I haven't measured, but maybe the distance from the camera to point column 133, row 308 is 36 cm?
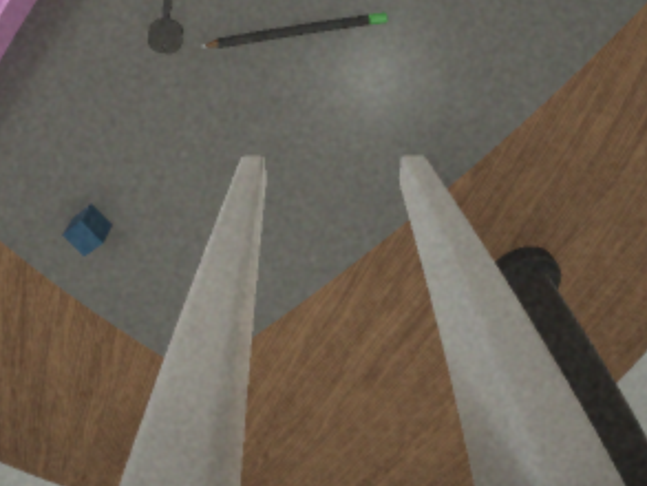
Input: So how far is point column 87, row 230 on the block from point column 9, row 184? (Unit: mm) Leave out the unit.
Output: 94
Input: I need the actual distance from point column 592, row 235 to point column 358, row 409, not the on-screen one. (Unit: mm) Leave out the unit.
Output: 347
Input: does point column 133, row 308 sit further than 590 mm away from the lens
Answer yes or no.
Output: No.
